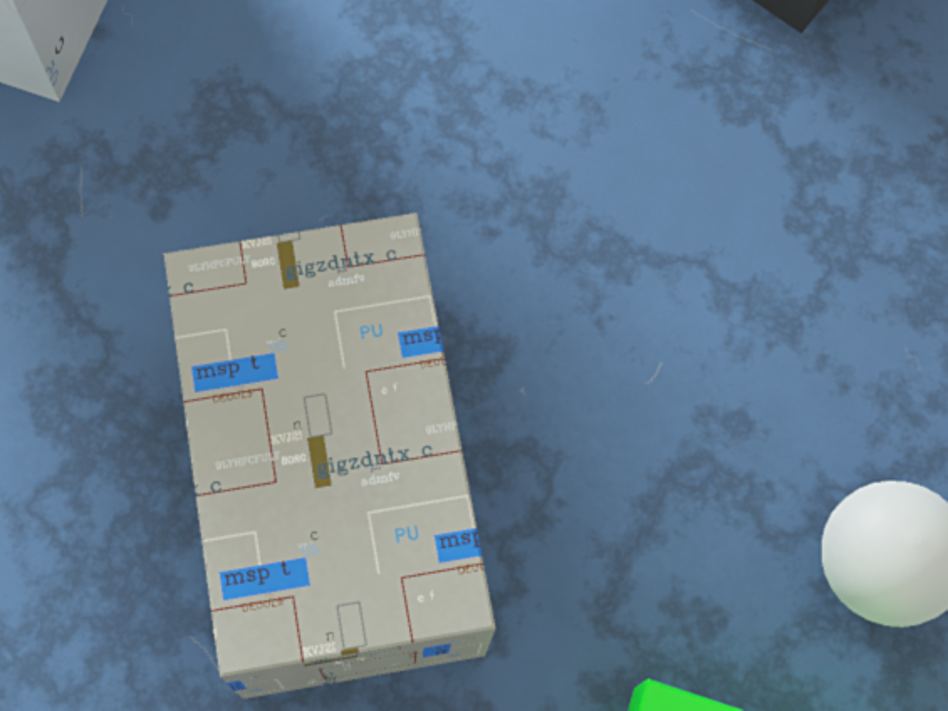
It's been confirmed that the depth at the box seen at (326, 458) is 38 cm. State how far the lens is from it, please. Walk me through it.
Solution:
Depth = 38.0 cm, as given
No estimate is needed, so the answer is 38.0 cm.
